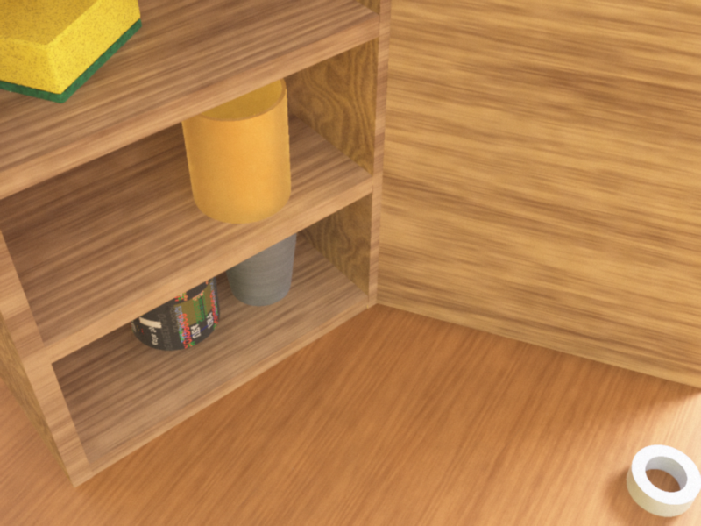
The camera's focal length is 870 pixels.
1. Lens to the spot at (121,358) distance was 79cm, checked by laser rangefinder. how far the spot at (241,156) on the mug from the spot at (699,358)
Roughly 44cm
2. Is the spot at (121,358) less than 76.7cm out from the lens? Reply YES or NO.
NO
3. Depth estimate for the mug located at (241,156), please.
Roughly 64.8cm
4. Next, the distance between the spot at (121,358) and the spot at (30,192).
Roughly 17.2cm
